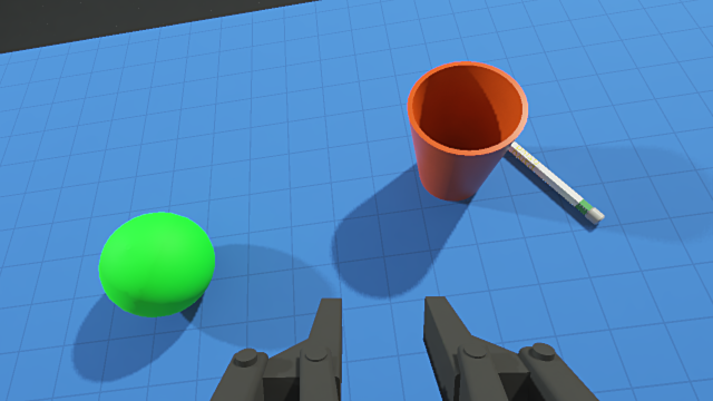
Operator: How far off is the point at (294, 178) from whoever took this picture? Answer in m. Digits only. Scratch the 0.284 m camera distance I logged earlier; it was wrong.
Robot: 0.31
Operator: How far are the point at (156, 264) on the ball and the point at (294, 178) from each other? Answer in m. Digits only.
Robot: 0.121
